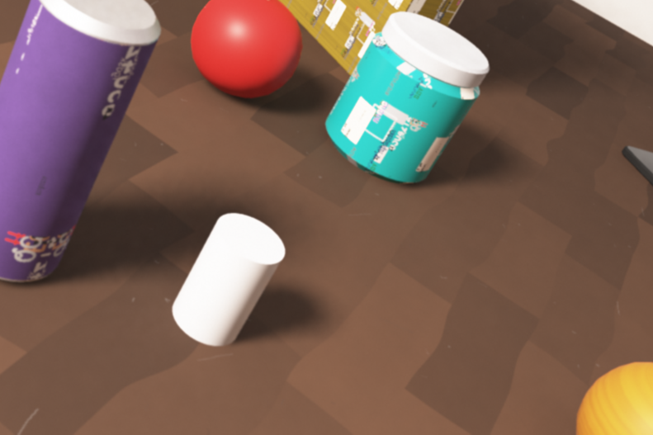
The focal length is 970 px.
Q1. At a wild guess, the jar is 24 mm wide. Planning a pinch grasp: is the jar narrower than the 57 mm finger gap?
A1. nope

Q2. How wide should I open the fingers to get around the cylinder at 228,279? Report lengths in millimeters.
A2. roughly 33 mm

